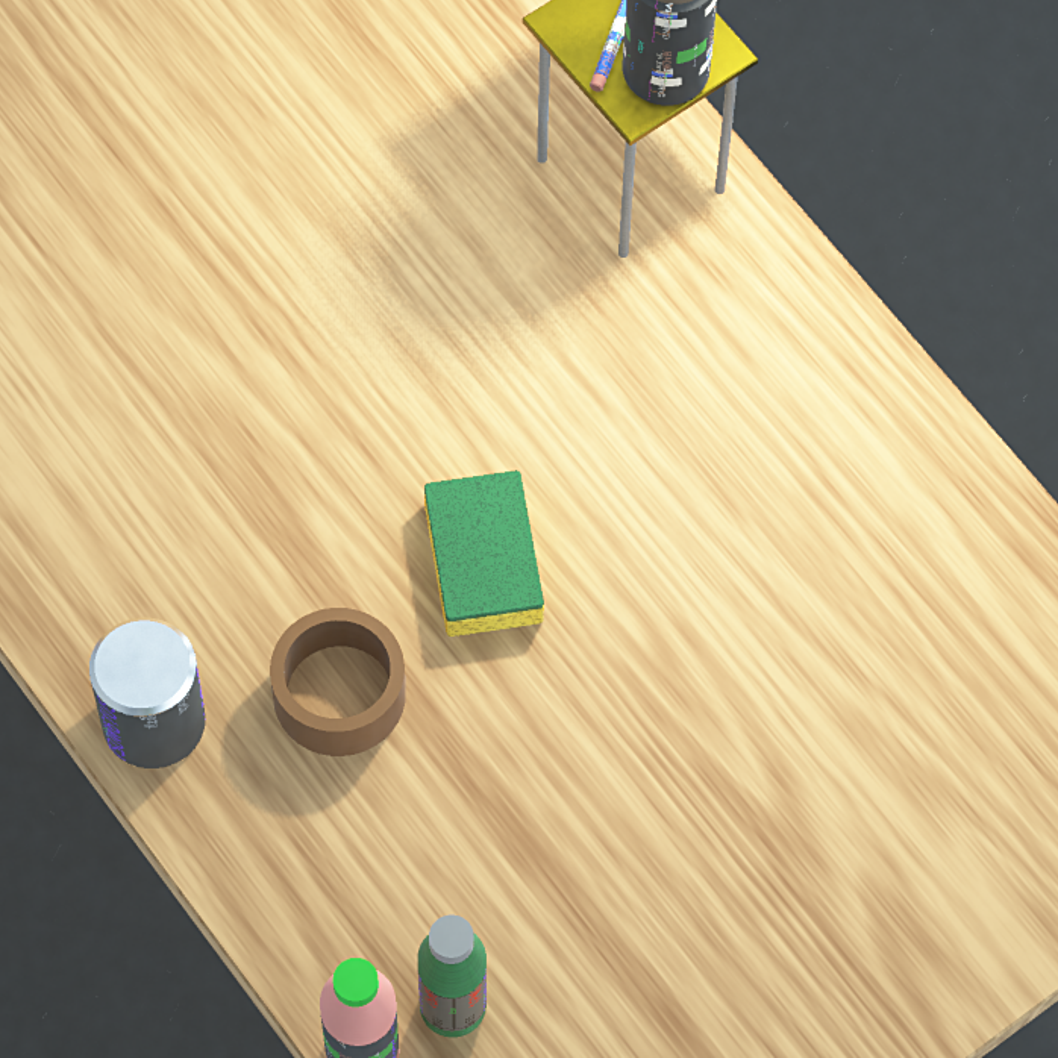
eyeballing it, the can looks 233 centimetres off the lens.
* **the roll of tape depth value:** 284 centimetres
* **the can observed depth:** 272 centimetres
